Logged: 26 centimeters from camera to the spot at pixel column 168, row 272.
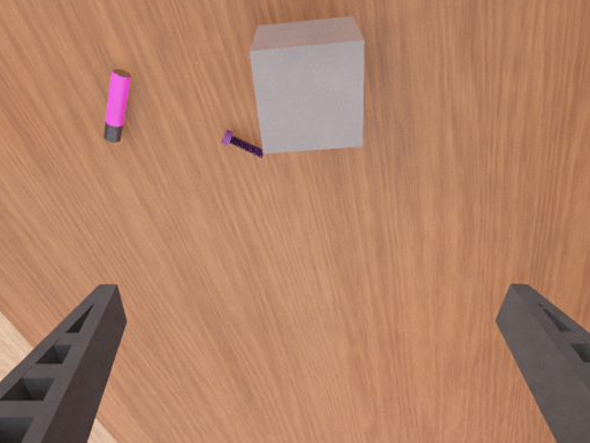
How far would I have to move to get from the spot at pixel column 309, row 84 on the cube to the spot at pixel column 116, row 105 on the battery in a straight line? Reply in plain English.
The distance from the spot at pixel column 309, row 84 on the cube to the spot at pixel column 116, row 105 on the battery is 9.1 centimeters.
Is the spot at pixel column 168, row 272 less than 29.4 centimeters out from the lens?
Yes
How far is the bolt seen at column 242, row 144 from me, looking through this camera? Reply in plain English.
The z-distance from the camera to the bolt seen at column 242, row 144 is 20.6 centimeters.
